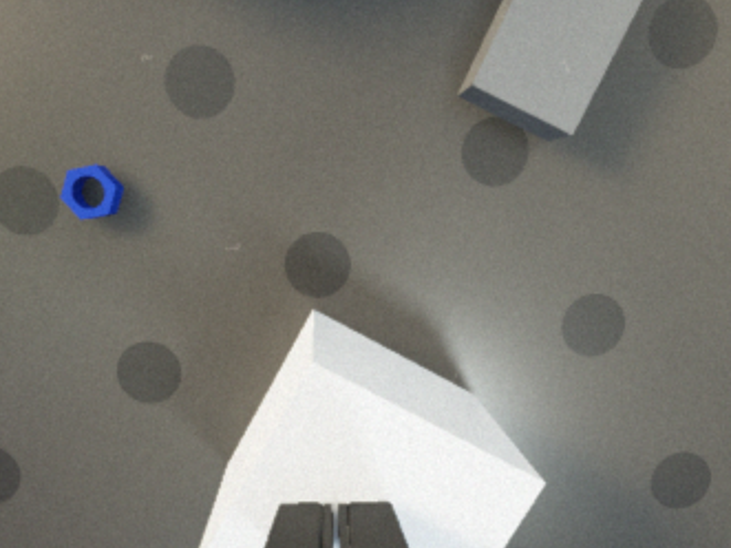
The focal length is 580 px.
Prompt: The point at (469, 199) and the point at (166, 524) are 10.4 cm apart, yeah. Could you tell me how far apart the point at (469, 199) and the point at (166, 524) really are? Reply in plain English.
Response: Between the point at (469, 199) and the point at (166, 524), the distance is 10.4 cm.

